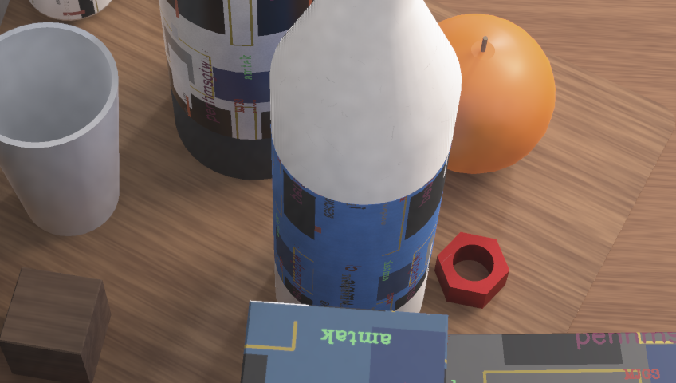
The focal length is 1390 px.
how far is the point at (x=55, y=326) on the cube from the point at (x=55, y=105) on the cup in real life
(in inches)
4.8
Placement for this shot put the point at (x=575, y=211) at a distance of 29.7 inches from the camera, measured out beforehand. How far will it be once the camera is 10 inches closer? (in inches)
19.7
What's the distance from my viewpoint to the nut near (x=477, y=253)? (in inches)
28.7
